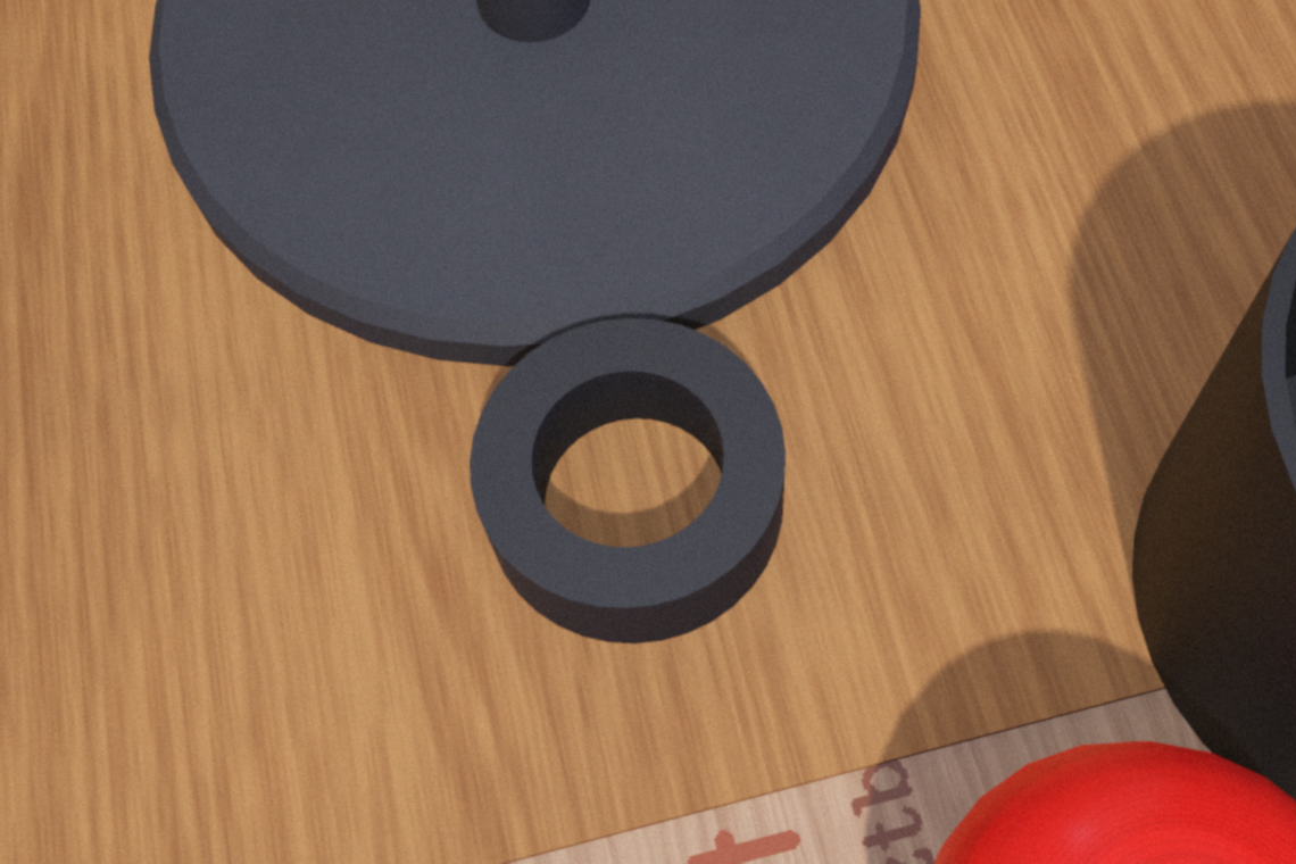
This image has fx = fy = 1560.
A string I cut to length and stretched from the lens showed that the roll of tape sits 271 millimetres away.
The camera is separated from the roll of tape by 271 millimetres.
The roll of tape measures 52 millimetres across.
